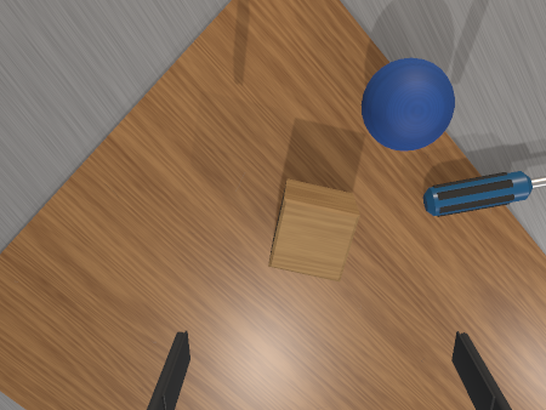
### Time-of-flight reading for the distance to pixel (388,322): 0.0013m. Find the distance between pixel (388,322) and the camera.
Roughly 0.254m. The 0.0013m figure must have the wrong number or unit.

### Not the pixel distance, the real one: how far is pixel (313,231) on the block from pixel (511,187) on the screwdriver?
0.098m

